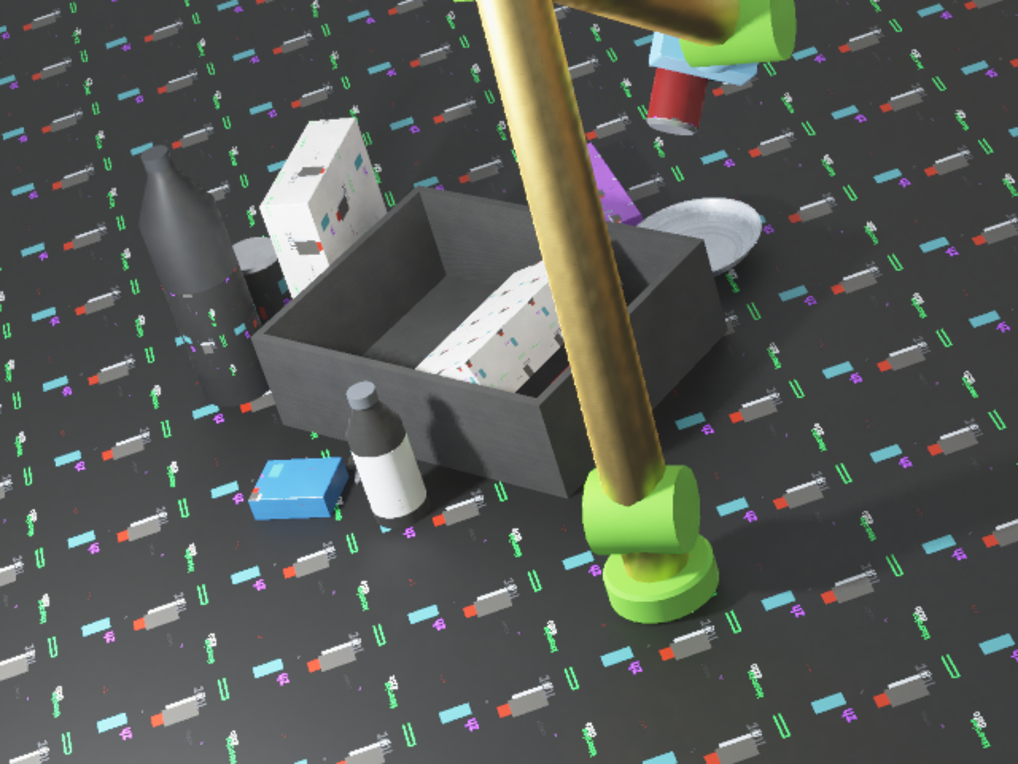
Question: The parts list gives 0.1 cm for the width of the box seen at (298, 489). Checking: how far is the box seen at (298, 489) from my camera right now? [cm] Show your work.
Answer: 0.1 cm can't be right, so I'll go by the picture.
Real size ≈ 9.6 cm
Endpoints: (253, 490), (343, 486)
Size in the image = sqrt((343 - 253)^2 + (490 - 486)^2) = 90 px
Focal length ≈ 3090 px
Distance from the camera = focal length * real size / size in the image = 3090 * 9.6 / 90 = 329.6 cm
